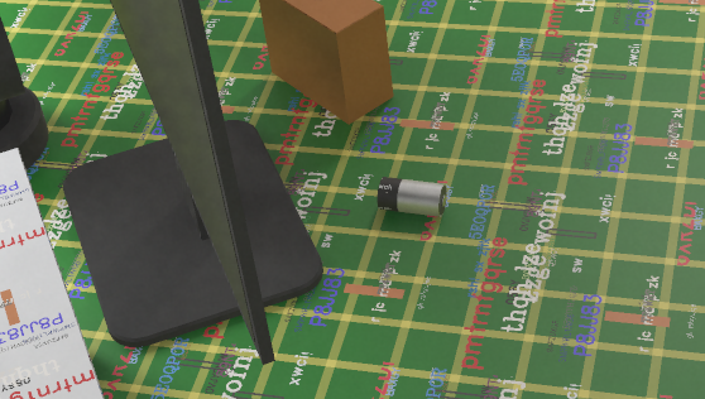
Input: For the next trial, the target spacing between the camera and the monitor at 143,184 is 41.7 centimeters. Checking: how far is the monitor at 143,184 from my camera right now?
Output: Roughly 124.6 centimeters from the viewpoint.
